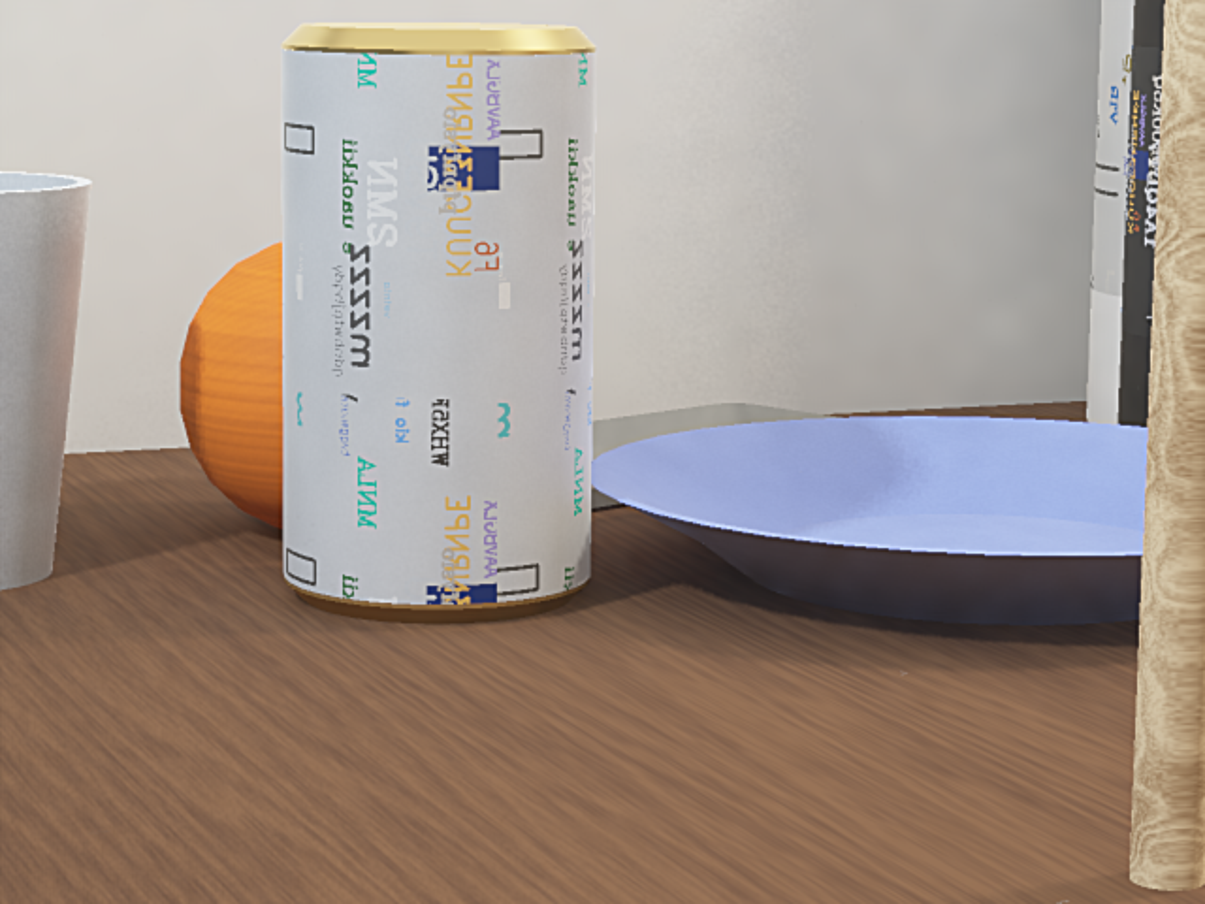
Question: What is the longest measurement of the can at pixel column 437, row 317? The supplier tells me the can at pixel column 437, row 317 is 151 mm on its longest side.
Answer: 151 mm

